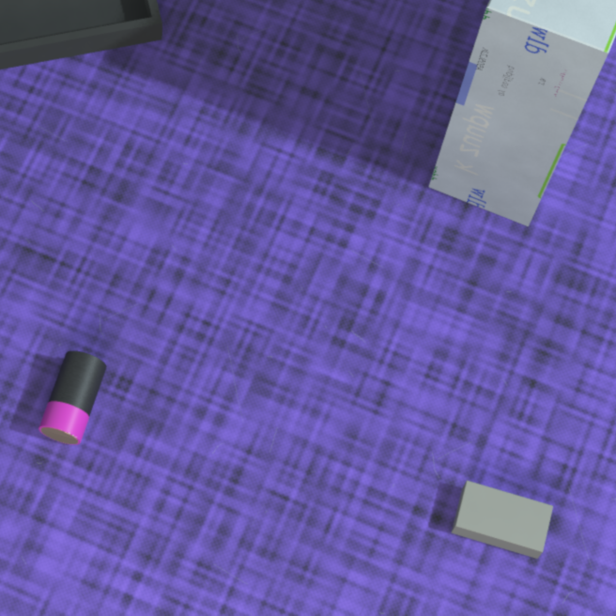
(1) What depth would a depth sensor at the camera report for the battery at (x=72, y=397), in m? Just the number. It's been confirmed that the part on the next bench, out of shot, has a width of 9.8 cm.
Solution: 1.036
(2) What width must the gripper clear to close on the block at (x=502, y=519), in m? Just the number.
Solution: 0.032
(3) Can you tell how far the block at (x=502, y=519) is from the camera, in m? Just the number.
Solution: 1.01
